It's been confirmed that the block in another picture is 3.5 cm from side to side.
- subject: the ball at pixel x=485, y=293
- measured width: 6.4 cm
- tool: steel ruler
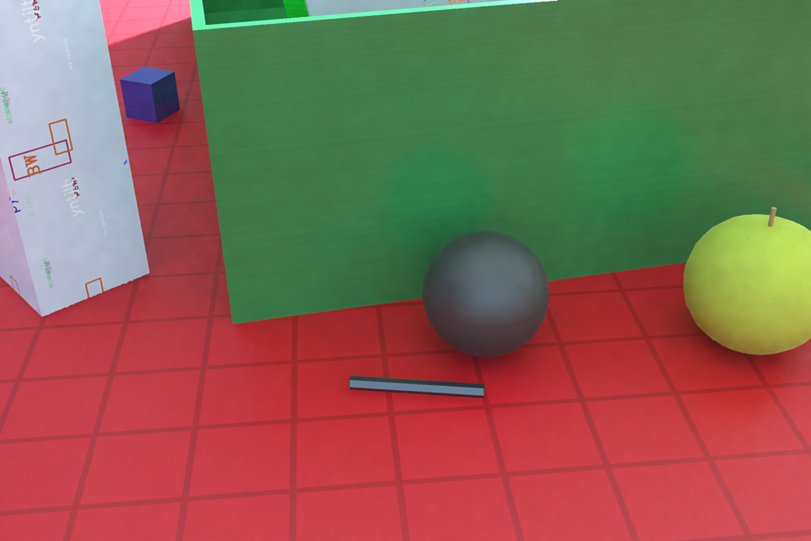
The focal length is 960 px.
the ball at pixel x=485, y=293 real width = 6.4 cm
